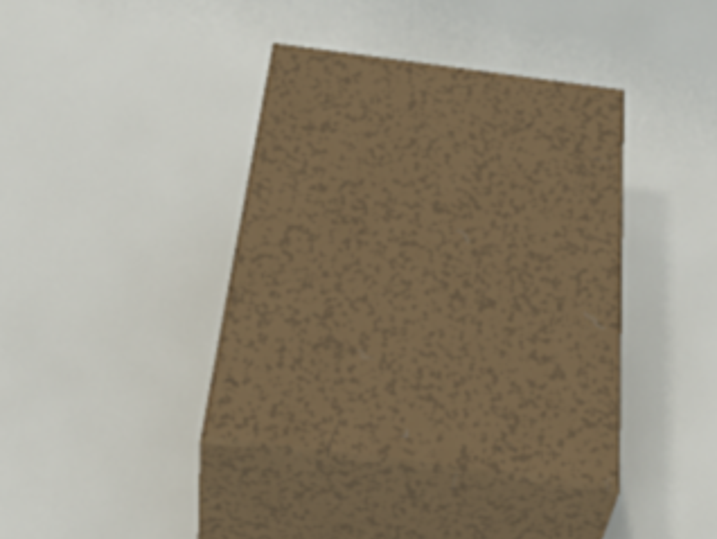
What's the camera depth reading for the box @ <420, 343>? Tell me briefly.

Depth: 11.6 inches.

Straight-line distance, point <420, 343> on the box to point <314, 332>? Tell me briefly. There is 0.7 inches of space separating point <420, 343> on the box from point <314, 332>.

Straight line: 0.7 inches.

